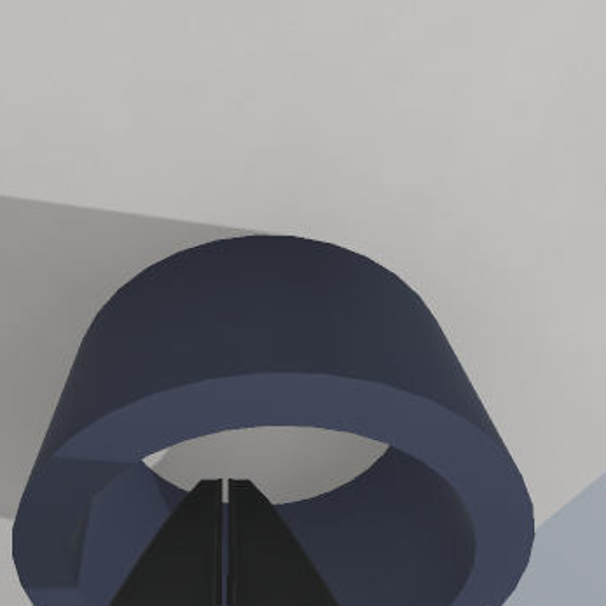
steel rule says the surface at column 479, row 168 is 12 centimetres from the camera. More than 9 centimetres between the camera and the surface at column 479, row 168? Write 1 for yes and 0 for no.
1
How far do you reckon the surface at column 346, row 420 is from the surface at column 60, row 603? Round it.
7 centimetres
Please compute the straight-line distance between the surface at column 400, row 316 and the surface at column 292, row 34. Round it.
5 centimetres
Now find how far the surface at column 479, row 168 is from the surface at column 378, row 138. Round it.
2 centimetres
